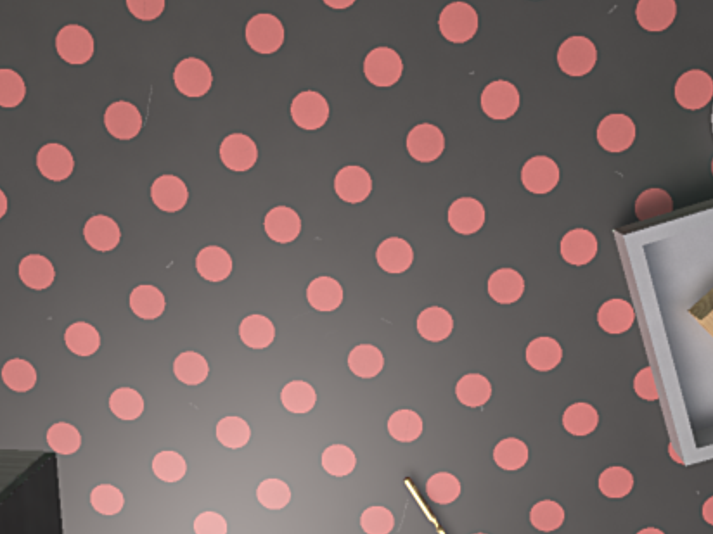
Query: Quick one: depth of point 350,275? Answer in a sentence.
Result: The distance from the camera to point 350,275 is 0.296 m.
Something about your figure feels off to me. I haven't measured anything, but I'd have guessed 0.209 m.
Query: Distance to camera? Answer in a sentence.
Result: The scene depth at point 350,275 is 0.296 m.
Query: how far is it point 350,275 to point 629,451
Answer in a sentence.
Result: As the crow flies, point 350,275 to point 629,451 is 0.163 m.
